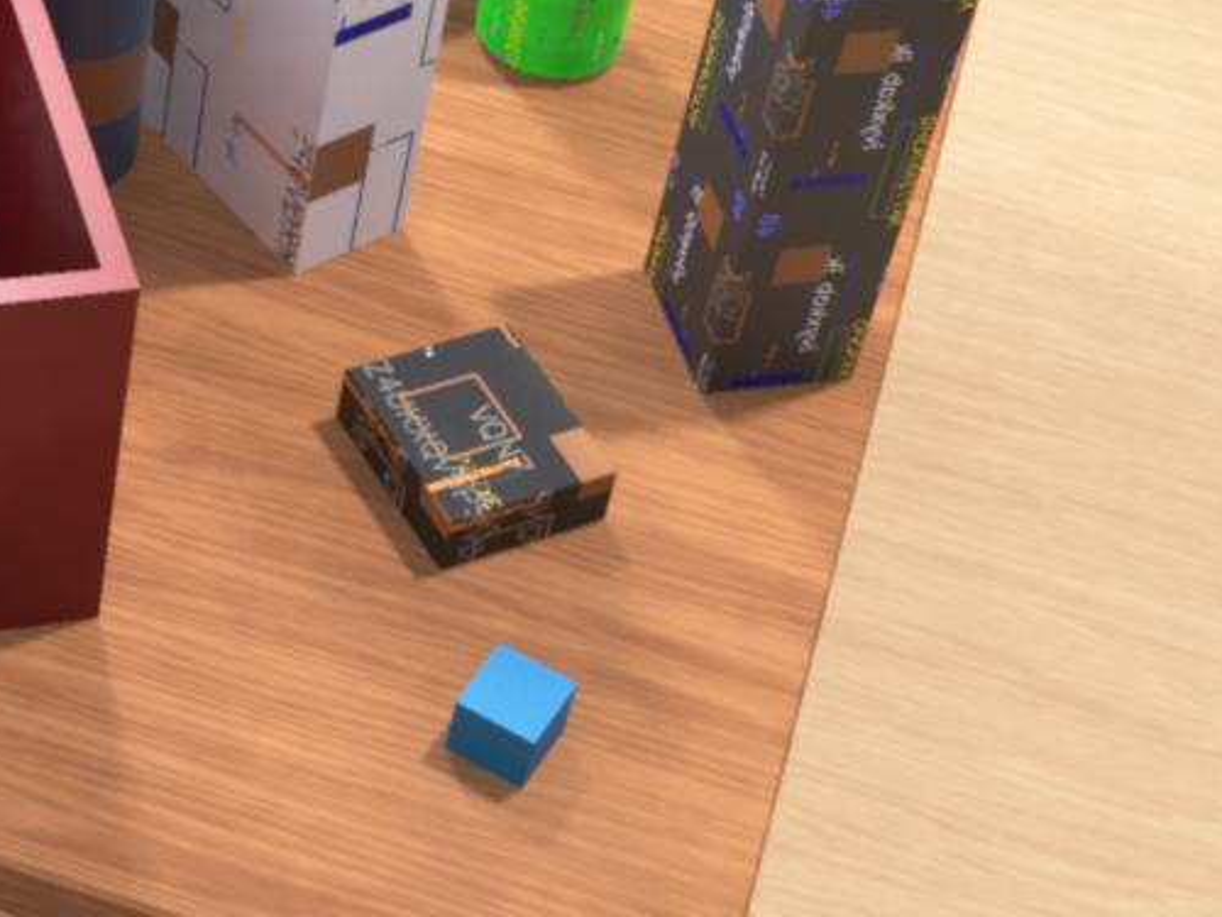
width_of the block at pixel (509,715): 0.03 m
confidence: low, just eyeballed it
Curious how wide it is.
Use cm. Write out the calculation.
Depth ≈ 122.7 cm
Edge pixels: (464, 691), (555, 740)
Apparent span = √((555 - 464)² + (740 - 691)²) = 103 px
Focal length ≈ 3460 px
Actual span = depth · apparent span / focal length = 122.7 · 103 / 3460 = 3.7 cm
